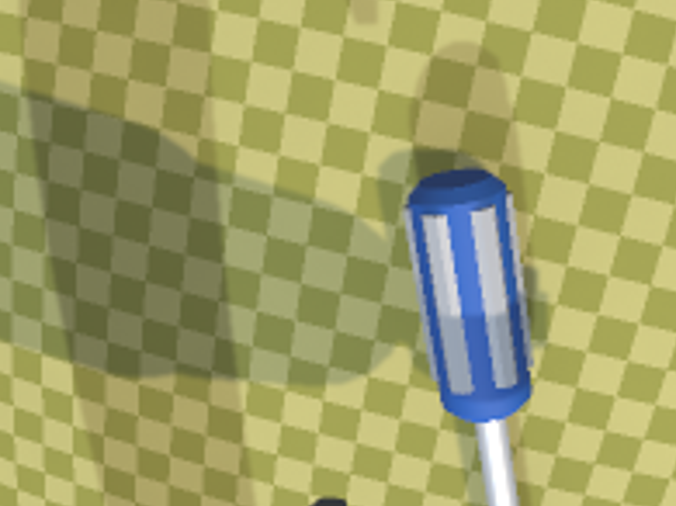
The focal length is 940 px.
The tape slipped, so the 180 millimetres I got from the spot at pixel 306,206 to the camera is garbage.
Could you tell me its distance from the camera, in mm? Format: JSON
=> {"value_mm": 232}
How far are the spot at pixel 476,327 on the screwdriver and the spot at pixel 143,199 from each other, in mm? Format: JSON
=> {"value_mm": 94}
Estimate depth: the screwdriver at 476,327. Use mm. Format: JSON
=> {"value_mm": 208}
